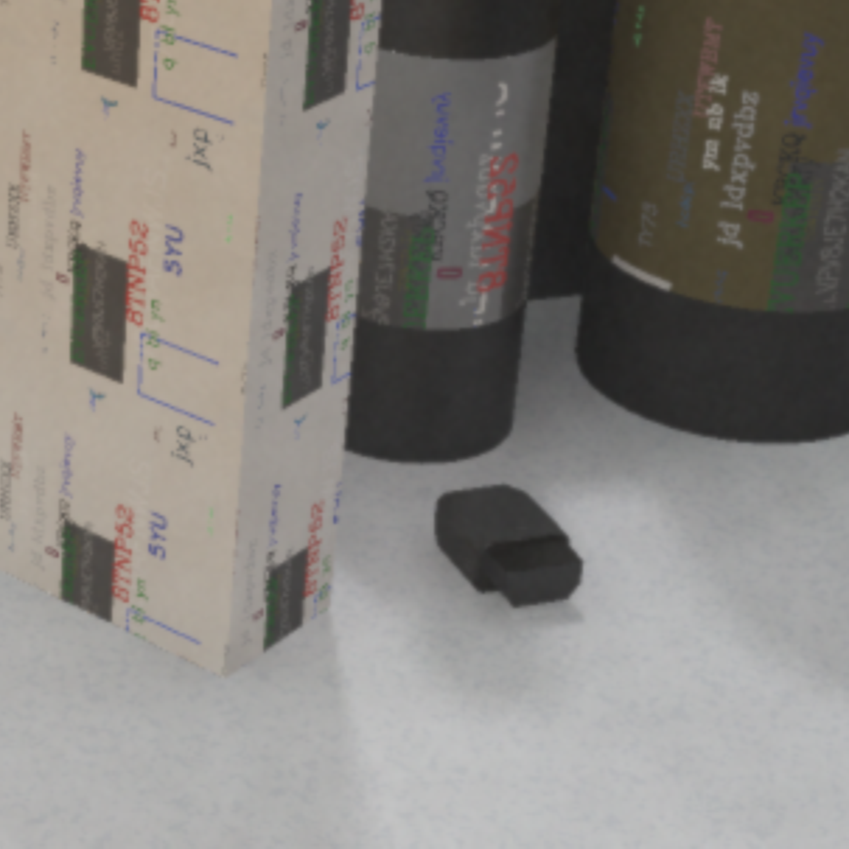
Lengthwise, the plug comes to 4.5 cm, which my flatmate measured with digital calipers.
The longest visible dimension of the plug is 4.5 cm.
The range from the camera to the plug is 78.3 cm.
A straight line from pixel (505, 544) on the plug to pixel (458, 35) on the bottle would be 14.6 cm long.
